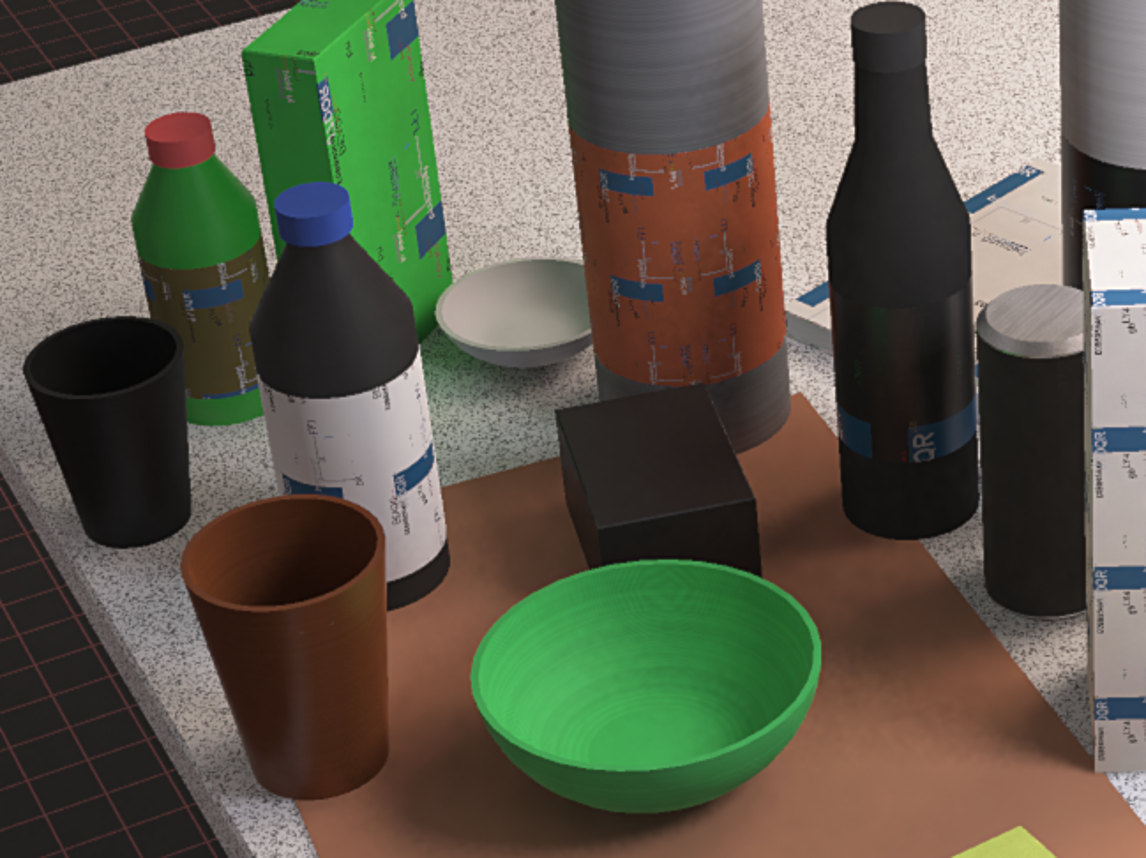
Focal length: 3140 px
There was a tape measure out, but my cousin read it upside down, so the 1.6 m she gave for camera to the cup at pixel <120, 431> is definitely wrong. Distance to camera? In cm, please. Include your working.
True span ~ 5.8 cm
Edge pixels: (48, 436), (185, 429)
Apparent span = sqrt((185 - 48)**2 + (436 - 429)**2) = 137 px
Depth = focal length * true span / apparent span = 3140 * 5.8 / 137 = 132.9 cm
